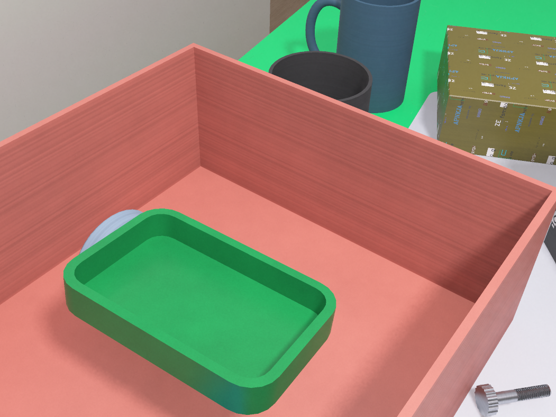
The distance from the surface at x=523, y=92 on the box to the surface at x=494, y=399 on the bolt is 12.4 inches.
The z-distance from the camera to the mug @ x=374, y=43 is 25.2 inches.
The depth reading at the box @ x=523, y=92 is 24.1 inches.
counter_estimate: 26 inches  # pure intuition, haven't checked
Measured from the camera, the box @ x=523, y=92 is 24.1 inches away.
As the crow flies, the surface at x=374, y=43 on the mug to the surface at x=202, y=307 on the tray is 14.6 inches.
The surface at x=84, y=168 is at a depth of 19.2 inches.
